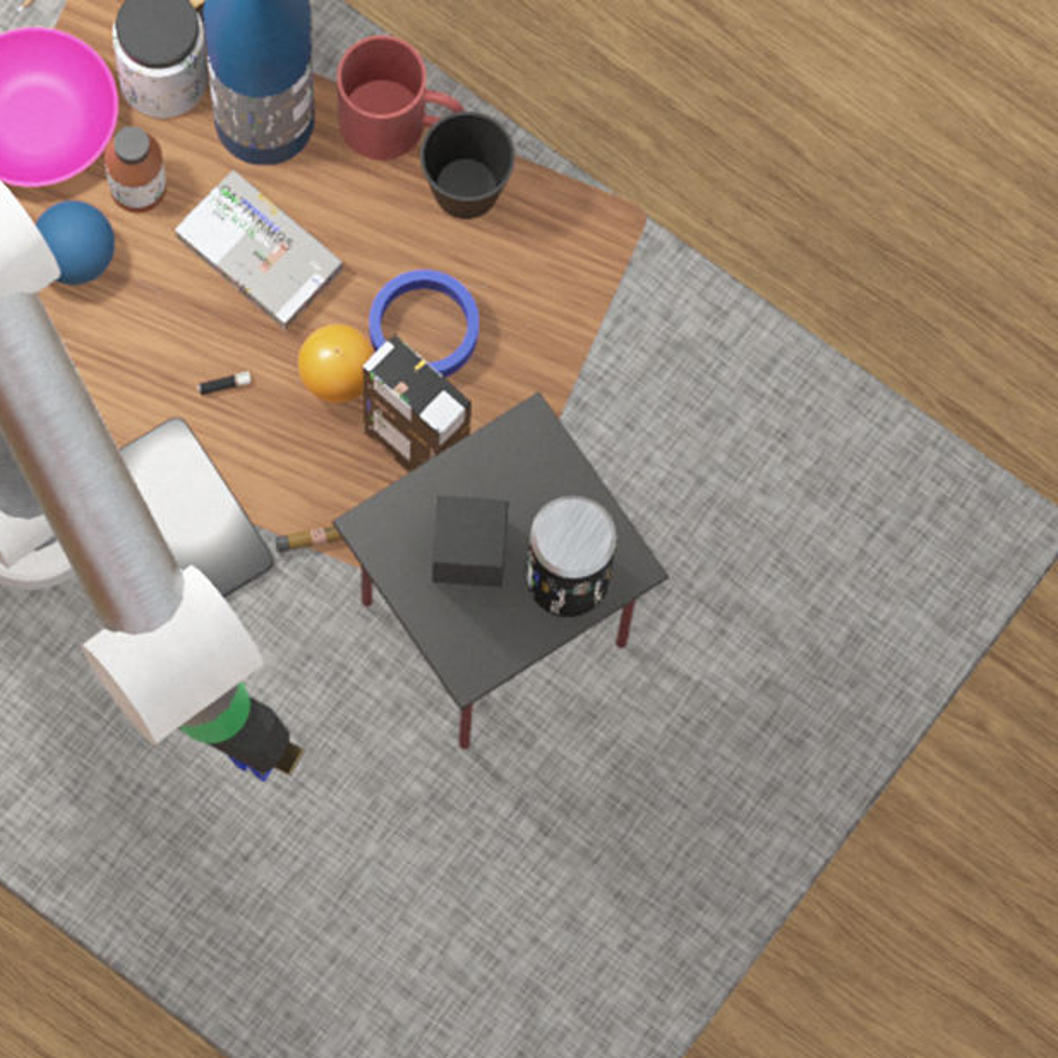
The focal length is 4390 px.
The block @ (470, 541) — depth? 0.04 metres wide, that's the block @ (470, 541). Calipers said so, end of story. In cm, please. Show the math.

Real size ≈ 4.0 cm (as stated)
Endpoints: (434, 538), (504, 543)
Size in the image = sqrt((504 - 434)^2 + (543 - 538)^2) = 70 px
Distance = focal length * real size / size in the image = 4390 * 4.0 / 70 = 250.9 cm
